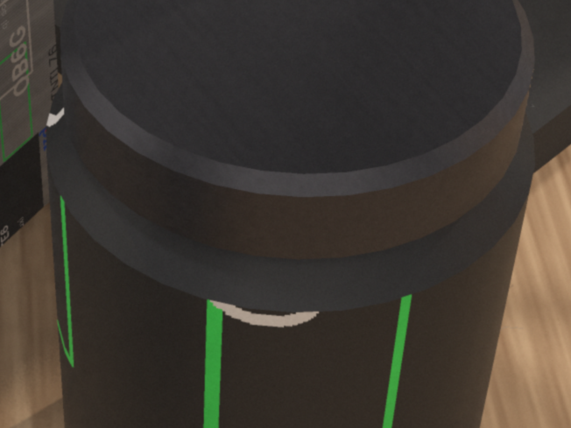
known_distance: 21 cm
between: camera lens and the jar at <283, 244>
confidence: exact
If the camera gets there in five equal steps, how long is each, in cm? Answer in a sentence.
That comes to 4.2 cm.
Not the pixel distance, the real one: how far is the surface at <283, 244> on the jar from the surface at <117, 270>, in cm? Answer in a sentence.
The 3D distance between the surface at <283, 244> on the jar and the surface at <117, 270> comes to 2.4 cm.
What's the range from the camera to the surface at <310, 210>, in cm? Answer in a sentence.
The camera depth at the surface at <310, 210> is 20.6 cm.
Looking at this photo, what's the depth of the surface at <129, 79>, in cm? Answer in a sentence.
The surface at <129, 79> sits 21.5 cm from the camera.
